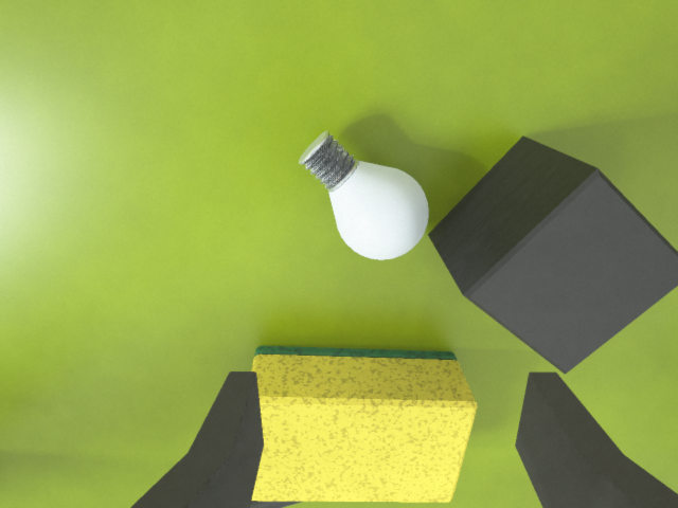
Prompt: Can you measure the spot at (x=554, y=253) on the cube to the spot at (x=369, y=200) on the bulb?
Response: ~66 millimeters.

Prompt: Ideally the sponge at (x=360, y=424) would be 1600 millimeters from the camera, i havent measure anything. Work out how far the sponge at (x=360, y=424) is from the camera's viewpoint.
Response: ~201 millimeters.

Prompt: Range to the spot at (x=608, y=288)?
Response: ~153 millimeters.

